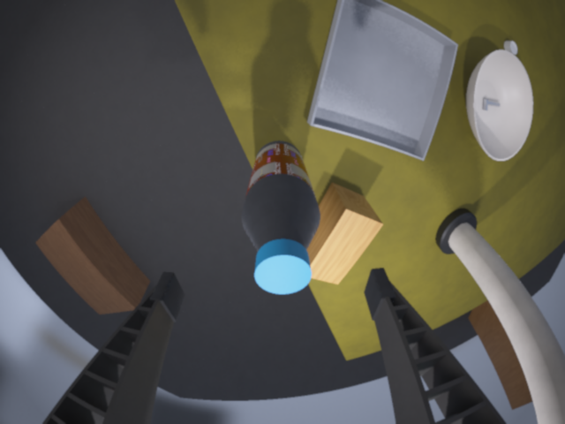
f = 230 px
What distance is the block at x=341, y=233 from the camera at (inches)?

Roughly 9.6 inches.

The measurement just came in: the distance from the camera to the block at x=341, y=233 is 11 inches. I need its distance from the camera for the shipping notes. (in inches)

11 inches.

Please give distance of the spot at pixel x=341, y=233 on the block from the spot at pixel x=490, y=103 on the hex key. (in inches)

Roughly 13.7 inches.

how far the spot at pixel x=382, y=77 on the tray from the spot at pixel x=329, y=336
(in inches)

Roughly 104.7 inches.

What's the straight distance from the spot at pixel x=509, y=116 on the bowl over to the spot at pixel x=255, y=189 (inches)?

Roughly 18.1 inches.

